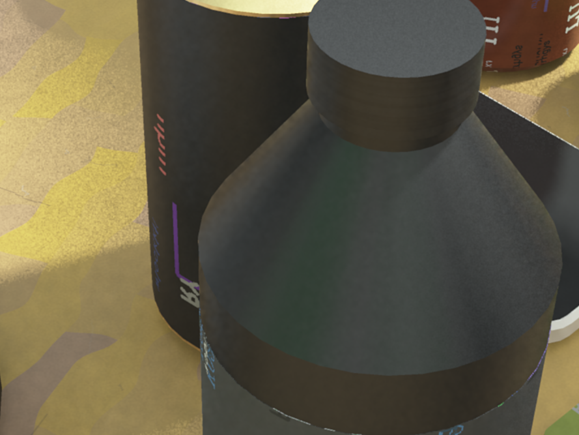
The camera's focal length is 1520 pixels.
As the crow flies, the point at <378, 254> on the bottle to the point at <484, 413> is 4 centimeters.
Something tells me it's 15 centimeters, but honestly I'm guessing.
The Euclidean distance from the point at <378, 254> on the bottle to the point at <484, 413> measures 4 centimeters.
